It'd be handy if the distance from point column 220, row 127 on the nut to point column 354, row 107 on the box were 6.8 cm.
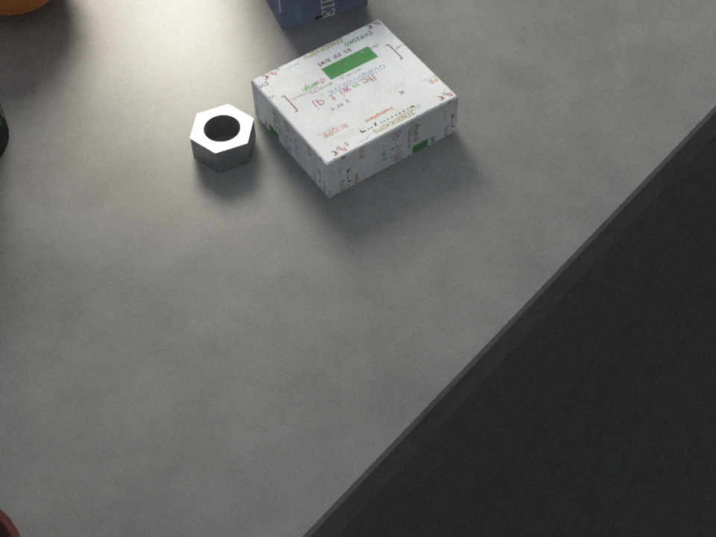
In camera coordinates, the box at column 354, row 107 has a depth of 74.9 cm.
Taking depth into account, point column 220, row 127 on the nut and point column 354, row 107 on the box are 7.9 cm apart.
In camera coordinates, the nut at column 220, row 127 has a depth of 77.2 cm.
